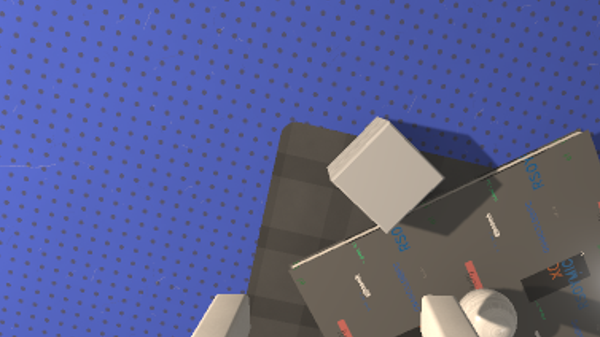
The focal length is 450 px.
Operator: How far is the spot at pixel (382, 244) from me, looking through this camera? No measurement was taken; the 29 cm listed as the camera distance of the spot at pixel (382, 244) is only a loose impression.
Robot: about 31.1 cm
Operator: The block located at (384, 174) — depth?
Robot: about 26.4 cm
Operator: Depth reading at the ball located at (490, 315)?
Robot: about 28.1 cm
